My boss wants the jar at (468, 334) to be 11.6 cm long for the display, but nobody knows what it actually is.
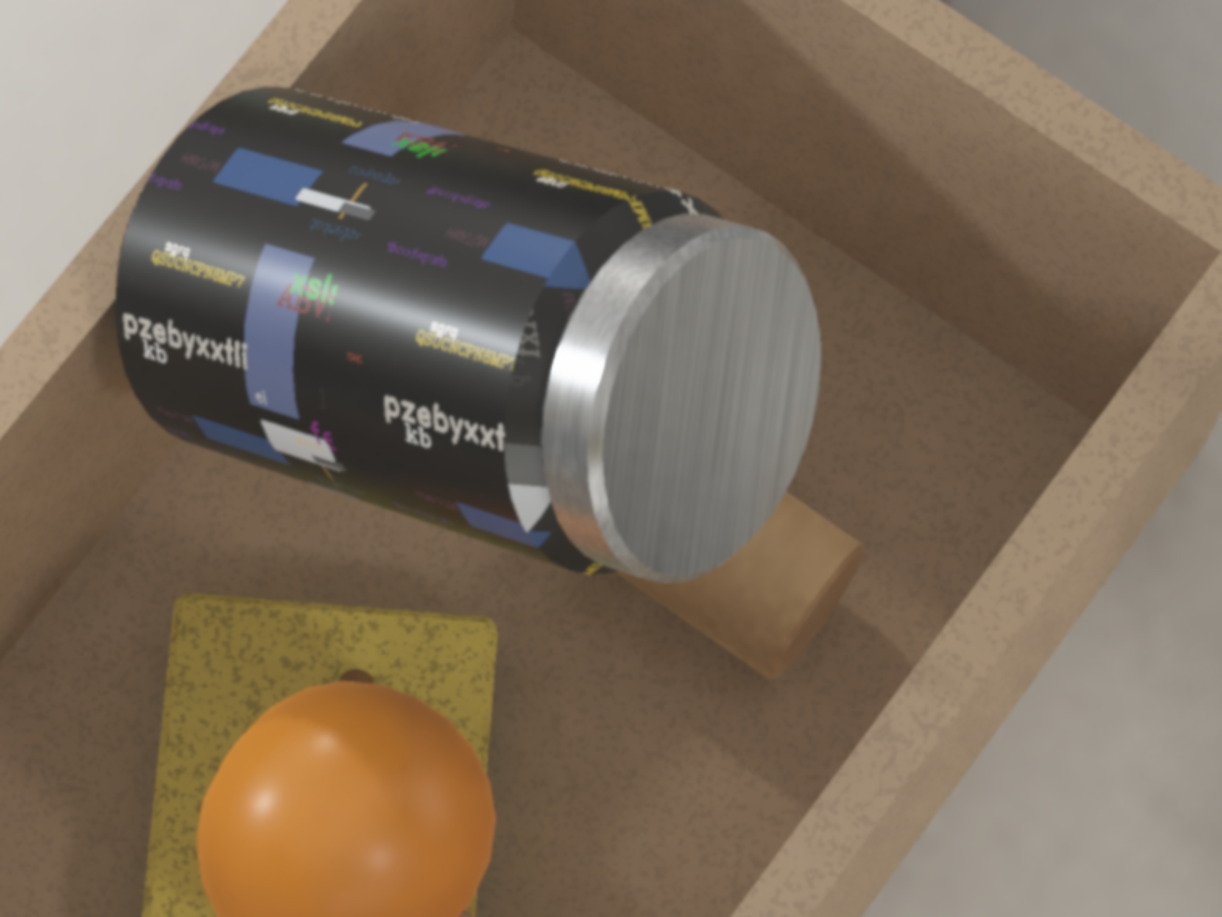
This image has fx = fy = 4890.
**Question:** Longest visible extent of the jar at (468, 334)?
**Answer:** 14.3 cm.

